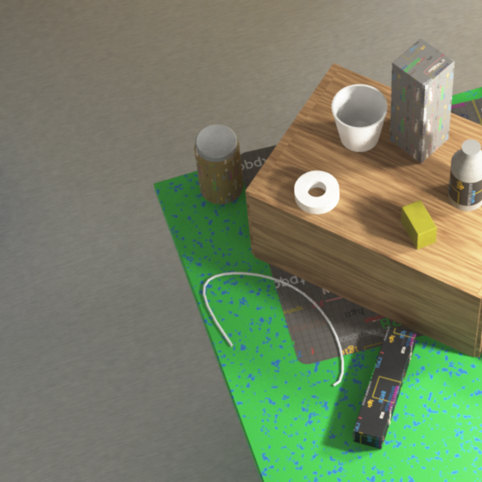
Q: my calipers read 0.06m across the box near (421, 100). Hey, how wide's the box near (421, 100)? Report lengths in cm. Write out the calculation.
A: True size = 6.0 cm (as stated)
Answer: 6.0 cm
